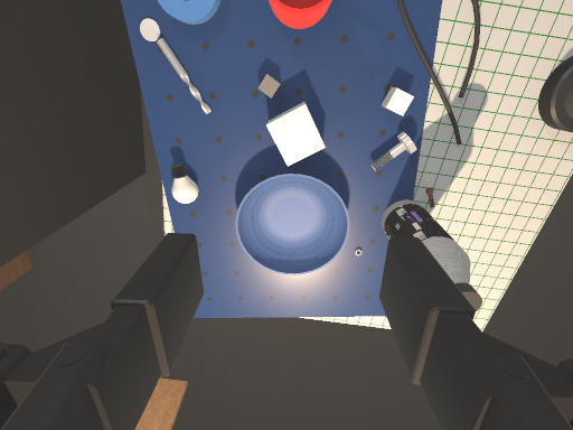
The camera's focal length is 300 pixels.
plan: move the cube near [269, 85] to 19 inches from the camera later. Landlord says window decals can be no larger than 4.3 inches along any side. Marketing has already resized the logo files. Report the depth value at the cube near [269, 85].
13.8 inches
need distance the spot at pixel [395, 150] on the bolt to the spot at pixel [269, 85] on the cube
6.9 inches
